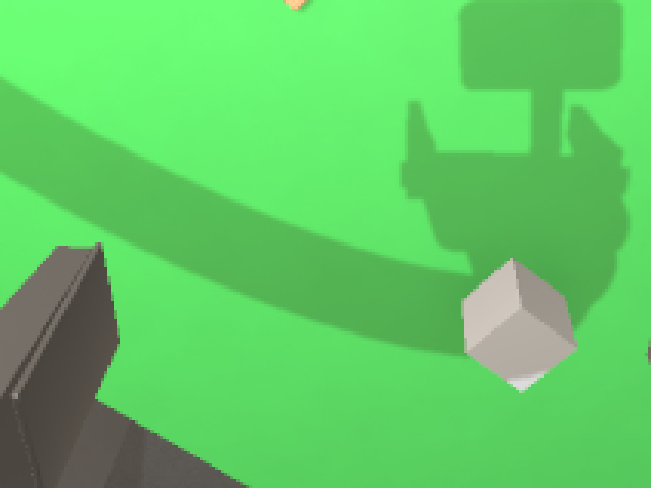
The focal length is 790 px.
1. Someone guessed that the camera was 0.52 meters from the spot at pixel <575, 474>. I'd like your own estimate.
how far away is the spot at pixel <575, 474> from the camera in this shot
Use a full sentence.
Relative to the camera, the spot at pixel <575, 474> sits at a depth of 0.696 meters.
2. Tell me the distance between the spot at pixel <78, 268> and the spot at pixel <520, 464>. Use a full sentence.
The Euclidean distance from the spot at pixel <78, 268> to the spot at pixel <520, 464> measures 0.646 meters.
